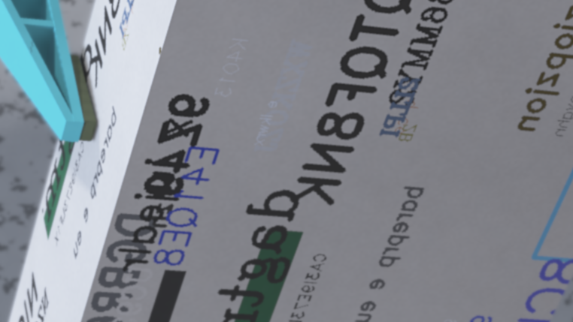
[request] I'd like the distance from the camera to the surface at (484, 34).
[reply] 31.1 centimetres
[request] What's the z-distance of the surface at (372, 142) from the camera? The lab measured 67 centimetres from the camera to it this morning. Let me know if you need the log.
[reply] 67 centimetres
